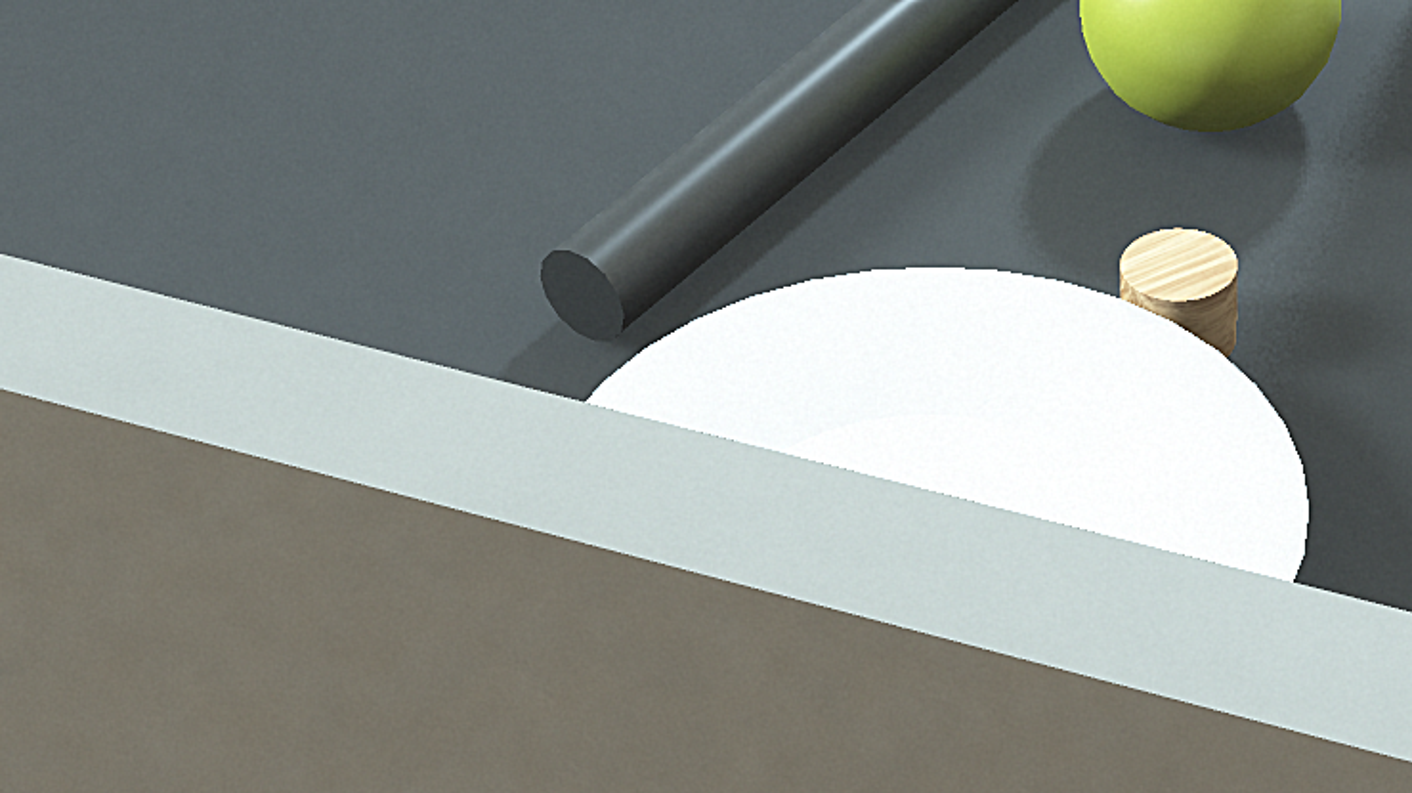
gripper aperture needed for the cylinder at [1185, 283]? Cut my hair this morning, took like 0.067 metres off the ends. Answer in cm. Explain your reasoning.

Depth ≈ 107.1 cm
Edges: (1129, 245), (1234, 304)
Size in the image = √((1234 − 1129)² + (304 − 245)²) = 120 px
Focal length ≈ 4680 px
Real size = depth × size in the image / focal length = 107.1 × 120 / 4680 = 2.7 cm
